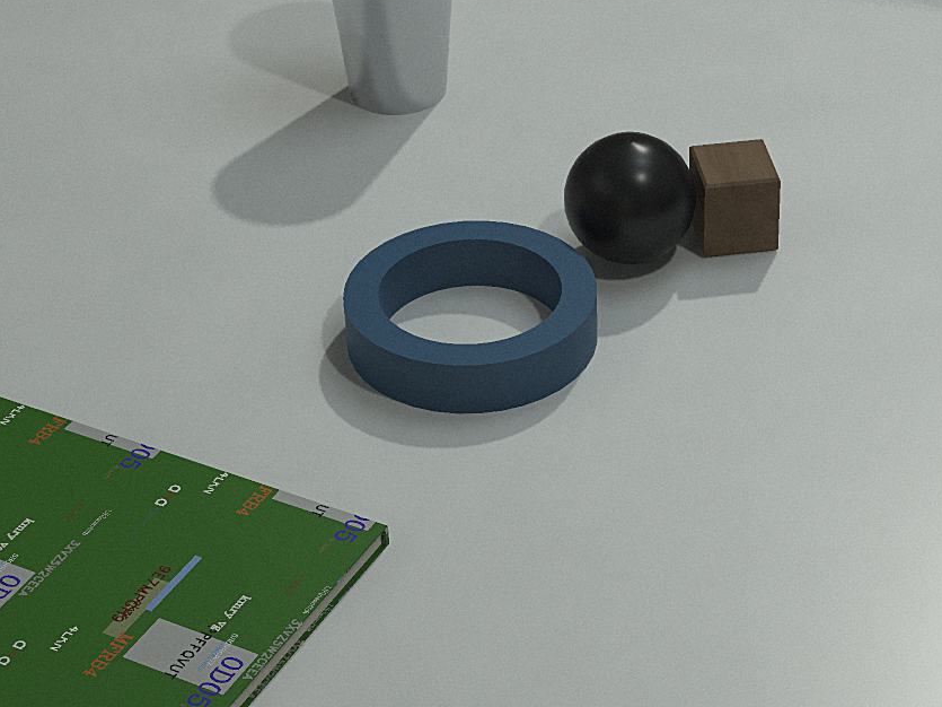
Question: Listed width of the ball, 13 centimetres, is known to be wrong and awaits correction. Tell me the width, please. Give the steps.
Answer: Depth ≈ 107.7 cm
Endpoints: (564, 198), (695, 198)
Size in pixels = 695 - 564 = 131 px
Focal length ≈ 2540 px
Real size = depth × size in pixels / focal length = 107.7 × 131 / 2540 = 5.6 cm
